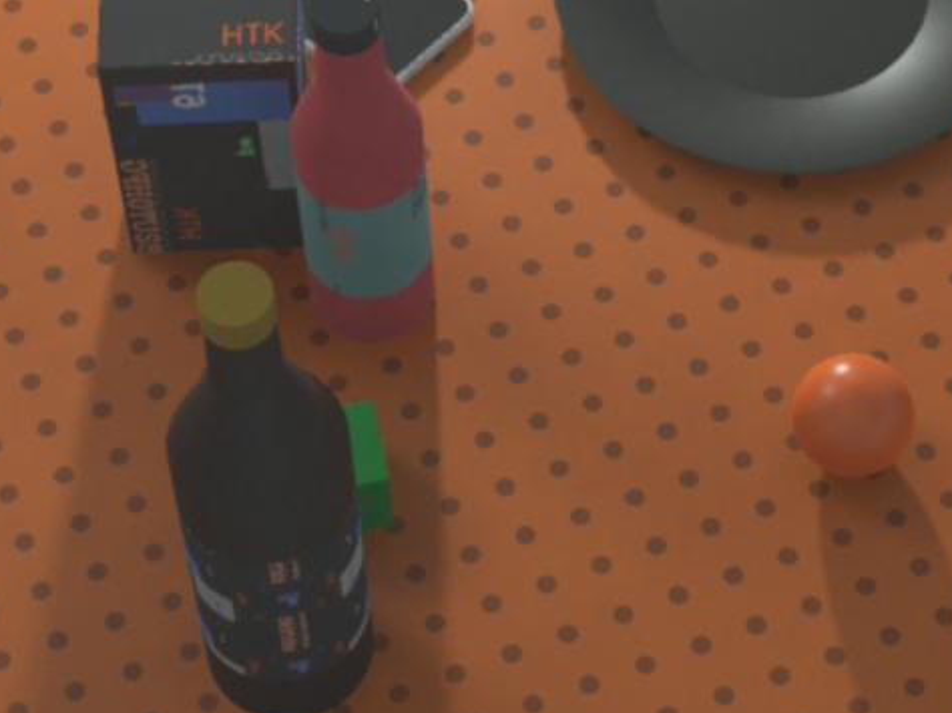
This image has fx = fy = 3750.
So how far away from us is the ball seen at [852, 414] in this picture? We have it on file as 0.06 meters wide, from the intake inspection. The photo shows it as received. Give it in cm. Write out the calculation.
Actual size ≈ 6.0 cm (from the question)
Endpoints: (810, 372), (897, 459)
Size in pixels = √((897 - 810)² + (459 - 372)²) = 123 px
Distance from the camera = focal length · actual size / size in pixels = 3750 · 6.0 / 123 = 182.9 cm
